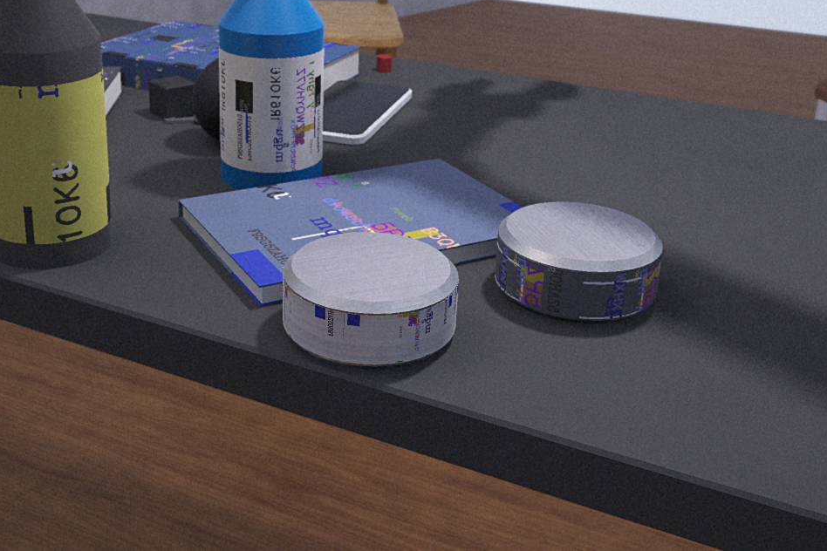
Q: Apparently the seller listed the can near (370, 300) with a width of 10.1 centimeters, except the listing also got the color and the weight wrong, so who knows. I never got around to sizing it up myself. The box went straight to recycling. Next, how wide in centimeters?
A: 8.1
